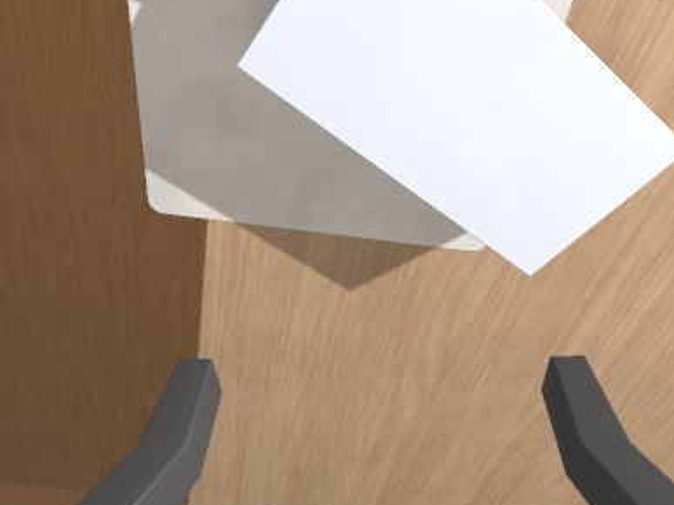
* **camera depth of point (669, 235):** 45 cm
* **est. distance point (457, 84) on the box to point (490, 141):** 4 cm
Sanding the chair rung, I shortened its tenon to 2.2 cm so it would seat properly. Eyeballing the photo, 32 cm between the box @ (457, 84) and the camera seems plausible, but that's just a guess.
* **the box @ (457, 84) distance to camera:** 30 cm
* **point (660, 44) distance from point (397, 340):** 33 cm
